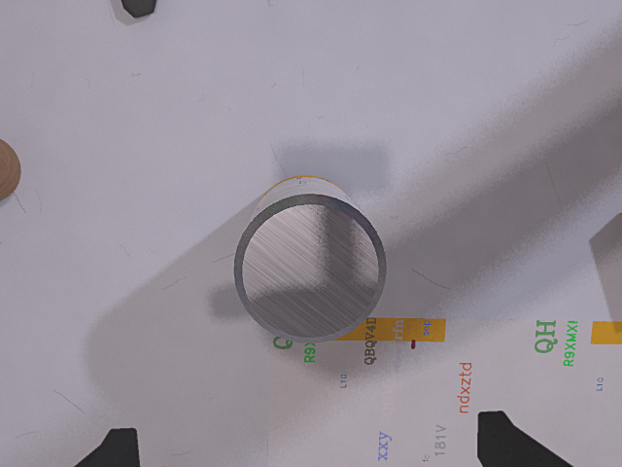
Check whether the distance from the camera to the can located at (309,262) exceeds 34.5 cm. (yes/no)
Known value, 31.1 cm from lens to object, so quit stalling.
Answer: No.
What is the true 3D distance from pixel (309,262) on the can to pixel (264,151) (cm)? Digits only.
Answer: 16.6
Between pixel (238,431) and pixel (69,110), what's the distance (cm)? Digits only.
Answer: 29
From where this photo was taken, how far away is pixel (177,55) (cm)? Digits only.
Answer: 43.9
